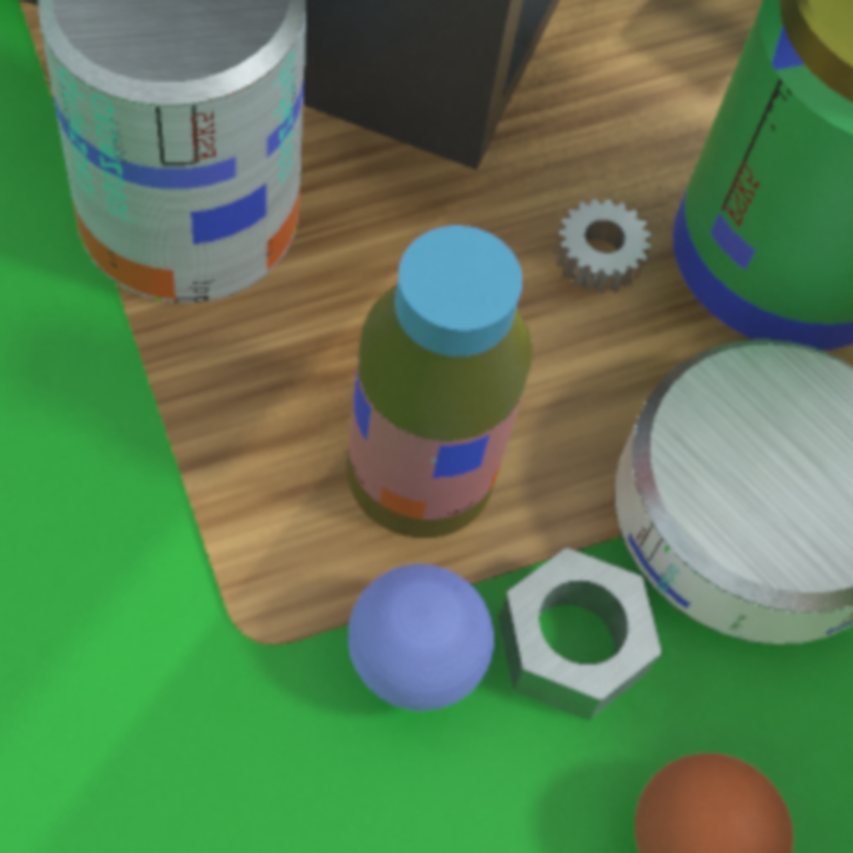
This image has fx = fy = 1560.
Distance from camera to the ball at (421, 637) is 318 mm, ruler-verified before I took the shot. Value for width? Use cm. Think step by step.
Depth ≈ 31.8 cm (given)
Opposite edges: (370, 687), (472, 586)
Size in the image = √((472 − 370)² + (687 − 586)²) = 144 px
Physical size = depth × size in the image ÷ focal length = 31.8 × 144 ÷ 1560 = 2.9 cm
